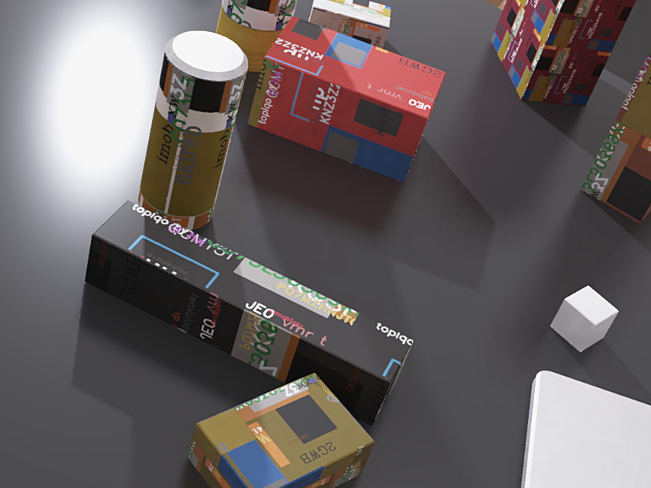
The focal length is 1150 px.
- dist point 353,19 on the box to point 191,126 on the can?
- 13 in
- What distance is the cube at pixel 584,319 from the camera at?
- 31.1 in
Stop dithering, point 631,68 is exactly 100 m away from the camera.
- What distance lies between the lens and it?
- I think there's been a mix-up: it looks like 102.5 in, not 100 m.
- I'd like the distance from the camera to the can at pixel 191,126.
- 28.7 in
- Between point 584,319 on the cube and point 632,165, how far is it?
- 7.3 in
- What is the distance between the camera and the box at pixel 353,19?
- 39.9 in
